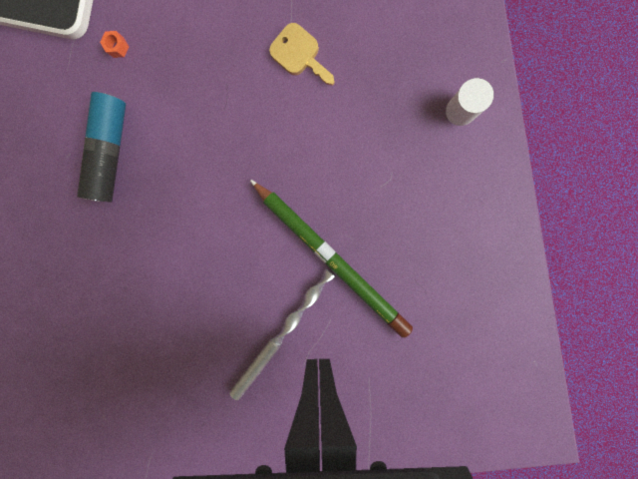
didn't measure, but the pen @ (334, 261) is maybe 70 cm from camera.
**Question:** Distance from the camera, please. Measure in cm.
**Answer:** approximately 18 cm

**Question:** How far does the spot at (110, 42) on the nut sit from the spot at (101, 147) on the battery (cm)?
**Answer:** approximately 7.2 cm

